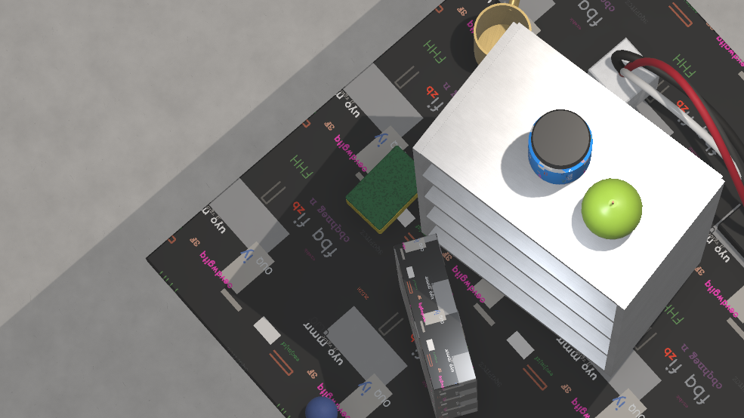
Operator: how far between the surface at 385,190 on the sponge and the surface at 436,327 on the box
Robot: Approximately 0.35 m
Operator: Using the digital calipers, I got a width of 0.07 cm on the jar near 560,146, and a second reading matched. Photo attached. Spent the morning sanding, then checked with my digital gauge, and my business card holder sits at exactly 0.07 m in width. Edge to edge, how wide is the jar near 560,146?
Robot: That 0.07 cm doesn't fit this picture. I'd estimate 0.07 m.
